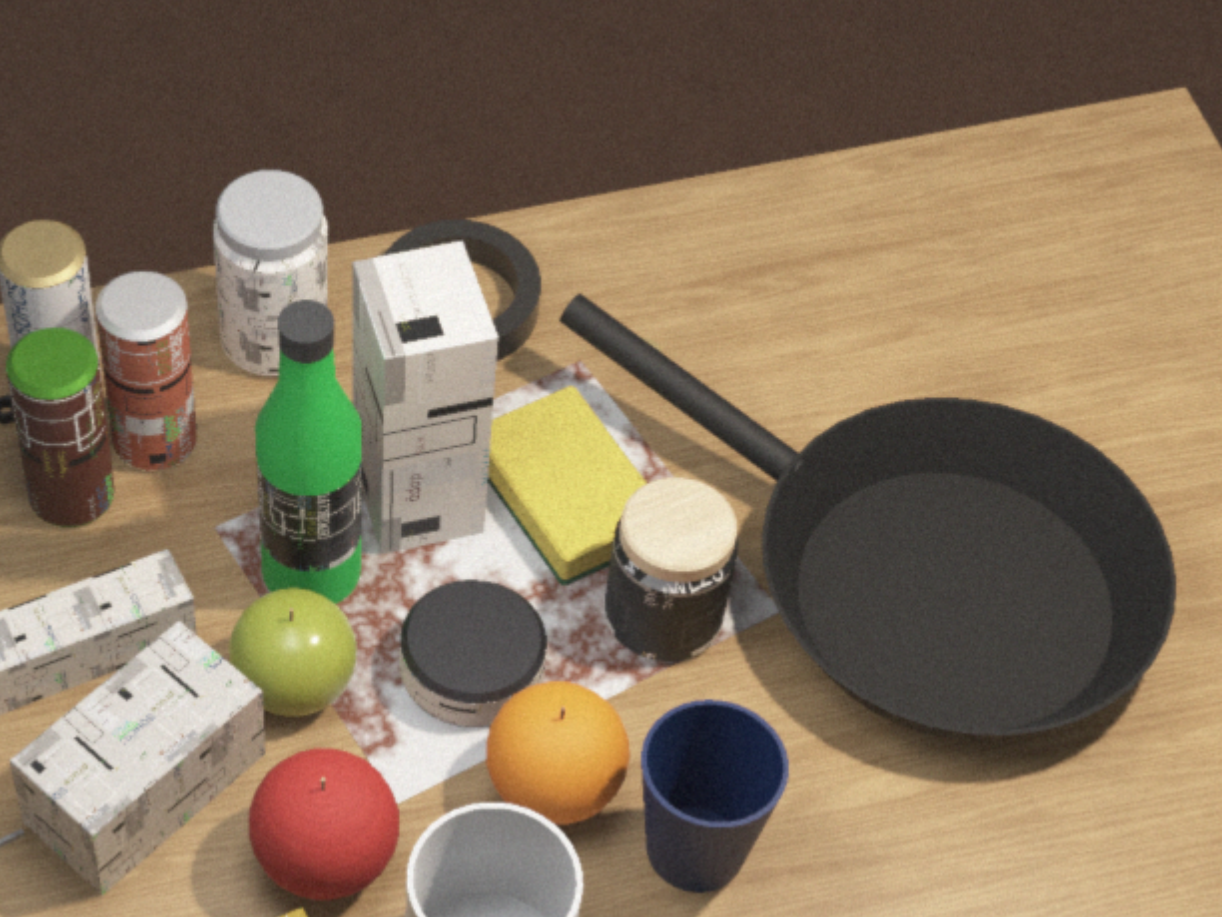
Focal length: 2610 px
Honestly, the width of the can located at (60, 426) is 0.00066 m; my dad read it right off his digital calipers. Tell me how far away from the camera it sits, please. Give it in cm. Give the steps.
0.00066 m can't be right, so I'll go by the picture.
Actual span ≈ 5.2 cm
Opposite edges: (16, 432), (105, 421)
Apparent span = √((105 - 16)² + (432 - 421)²) = 90 px
Distance from the camera = focal length · actual span / apparent span = 2610 · 5.2 / 90 = 150.8 cm
